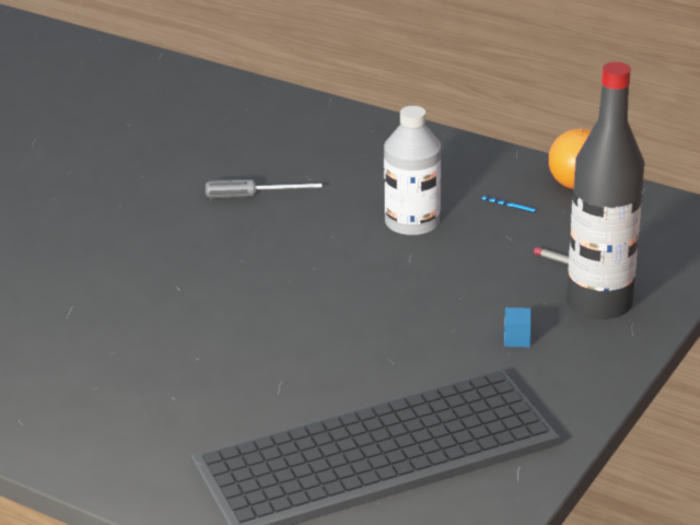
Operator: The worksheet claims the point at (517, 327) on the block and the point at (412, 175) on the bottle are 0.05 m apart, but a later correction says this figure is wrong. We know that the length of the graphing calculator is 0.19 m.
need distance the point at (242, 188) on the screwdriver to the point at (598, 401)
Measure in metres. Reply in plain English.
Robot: About 0.58 m.
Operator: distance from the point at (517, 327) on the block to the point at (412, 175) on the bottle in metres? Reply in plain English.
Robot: It comes to 0.26 m.
